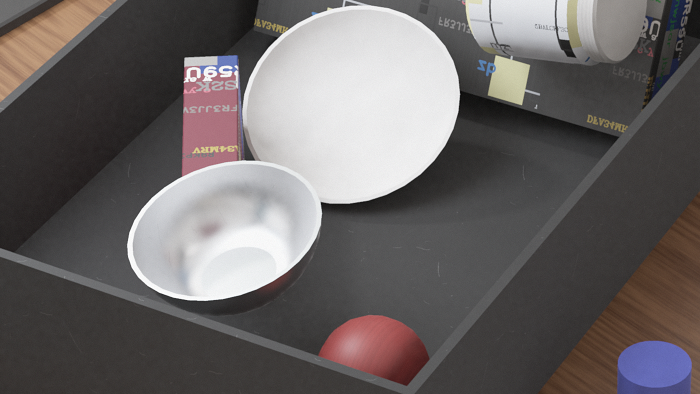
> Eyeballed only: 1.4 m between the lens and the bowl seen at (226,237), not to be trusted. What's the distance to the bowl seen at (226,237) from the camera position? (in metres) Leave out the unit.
2.1
